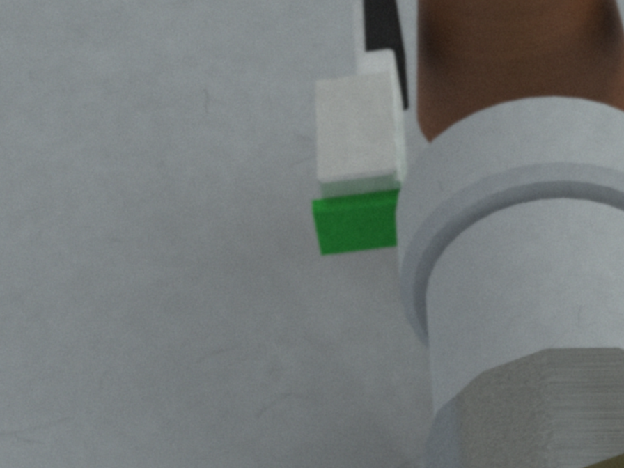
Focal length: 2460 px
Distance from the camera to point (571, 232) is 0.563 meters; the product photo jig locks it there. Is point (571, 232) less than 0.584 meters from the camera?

yep

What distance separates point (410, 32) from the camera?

~0.855 meters

